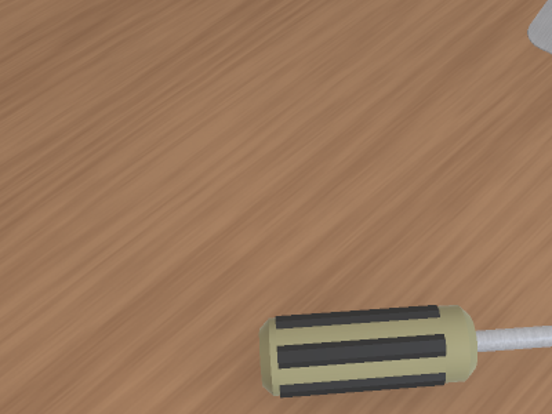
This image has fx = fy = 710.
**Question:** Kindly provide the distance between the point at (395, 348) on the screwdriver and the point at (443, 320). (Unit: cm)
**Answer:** 1.7 centimetres

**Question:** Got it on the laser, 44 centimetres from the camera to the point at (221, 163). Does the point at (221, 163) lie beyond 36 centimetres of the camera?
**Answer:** yep

